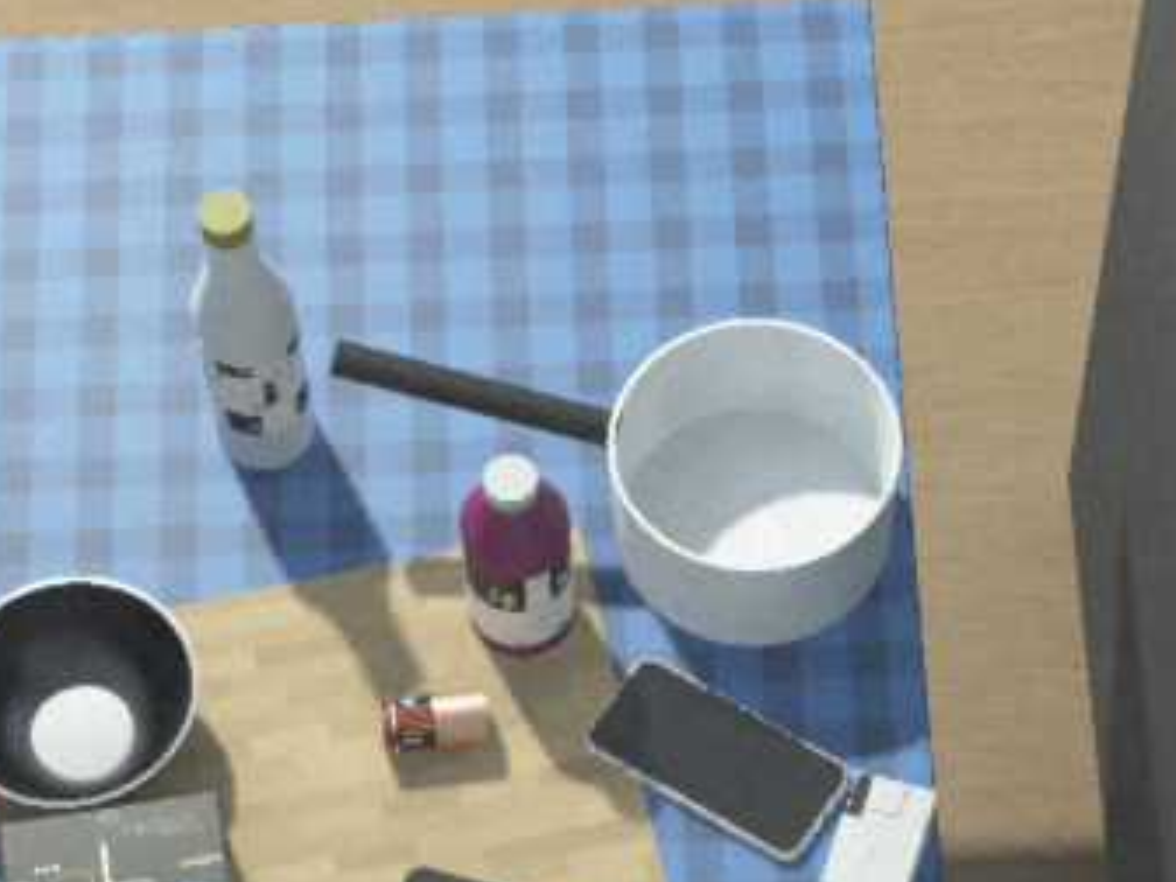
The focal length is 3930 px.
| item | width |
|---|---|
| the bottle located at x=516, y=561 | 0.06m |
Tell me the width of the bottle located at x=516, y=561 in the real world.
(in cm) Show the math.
Actual size: about 6.0 cm (from the question)
There's nothing to calculate: the width is 6.0 cm.
